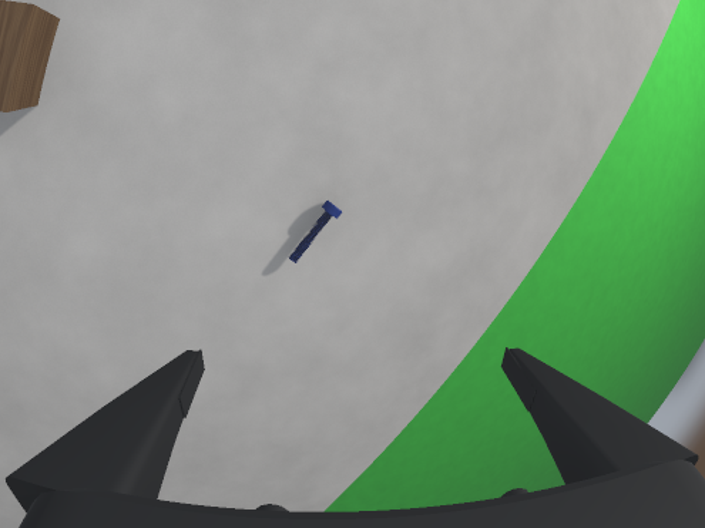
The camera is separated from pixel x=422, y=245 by 28.2 cm.
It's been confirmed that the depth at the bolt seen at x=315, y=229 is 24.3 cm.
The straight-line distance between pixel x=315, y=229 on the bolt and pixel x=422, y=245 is 8.5 cm.
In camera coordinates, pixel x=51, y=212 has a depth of 18.2 cm.
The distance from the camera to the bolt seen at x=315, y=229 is 24.3 cm.
